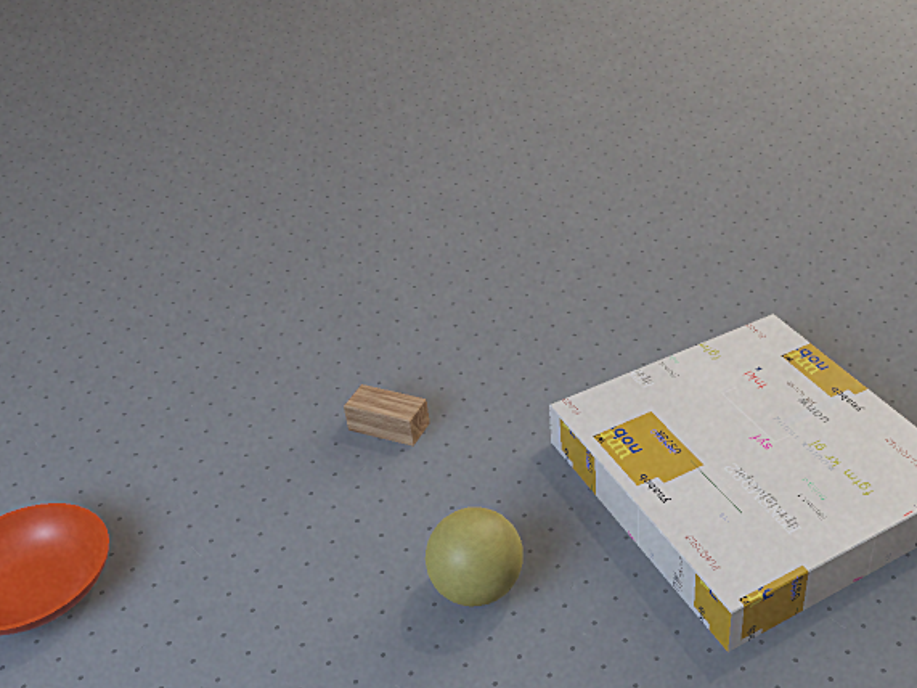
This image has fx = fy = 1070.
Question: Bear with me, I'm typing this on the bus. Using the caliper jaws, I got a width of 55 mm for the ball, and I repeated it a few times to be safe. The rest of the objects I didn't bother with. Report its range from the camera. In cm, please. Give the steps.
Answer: Actual size: about 5.5 cm (given)
Edge pixels: (426, 556), (522, 556)
Apparent size = 522 - 426 = 96 px
Distance = focal length * actual size / apparent size = 1070 * 5.5 / 96 = 61.3 cm
